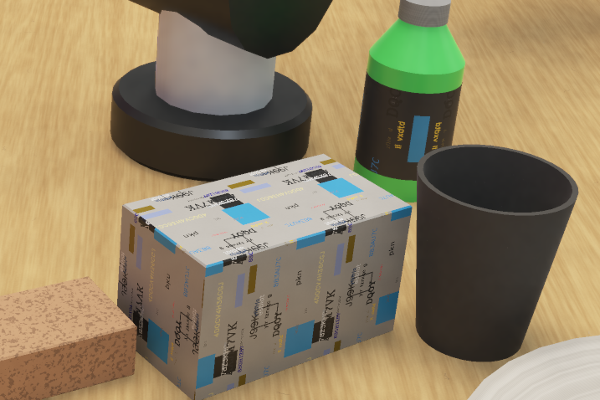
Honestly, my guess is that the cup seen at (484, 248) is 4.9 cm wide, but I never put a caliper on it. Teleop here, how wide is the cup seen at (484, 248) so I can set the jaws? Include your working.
Depth ≈ 68.5 cm
Endpoints: (416, 252), (555, 254)
Size in pixels = √((555 − 416)² + (254 − 252)²) = 139 px
Focal length ≈ 1390 px
Physical size = depth × size in pixels ÷ focal length = 68.5 × 139 ÷ 1390 = 6.8 cm
